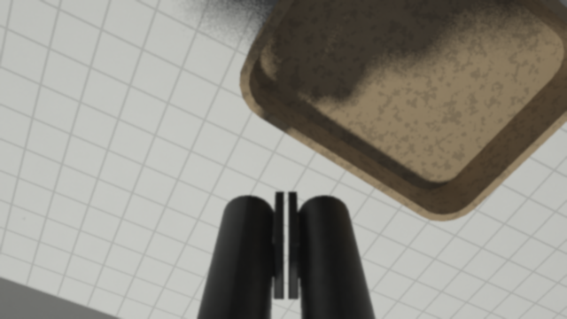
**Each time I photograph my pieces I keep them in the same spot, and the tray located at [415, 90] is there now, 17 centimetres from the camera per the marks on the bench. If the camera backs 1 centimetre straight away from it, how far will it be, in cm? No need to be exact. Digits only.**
18

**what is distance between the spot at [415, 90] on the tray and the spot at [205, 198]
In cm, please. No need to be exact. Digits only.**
11

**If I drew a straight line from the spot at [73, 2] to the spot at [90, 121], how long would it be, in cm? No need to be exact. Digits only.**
5

